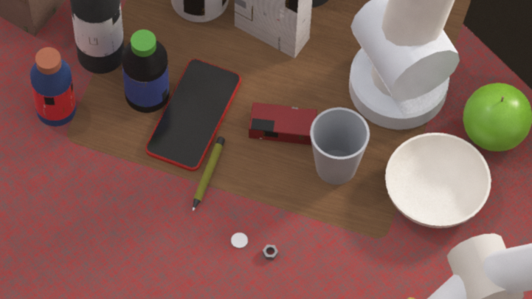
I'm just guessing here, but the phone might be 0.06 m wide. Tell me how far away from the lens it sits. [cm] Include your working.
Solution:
Real size ≈ 7.1 cm
Edges: (168, 102), (218, 127)
Size in pixels = √((218 − 168)² + (127 − 102)²) = 56 px
Focal length ≈ 1860 px
Depth = focal length × real size ÷ size in pixels = 1860 × 7.1 ÷ 56 = 235.8 cm
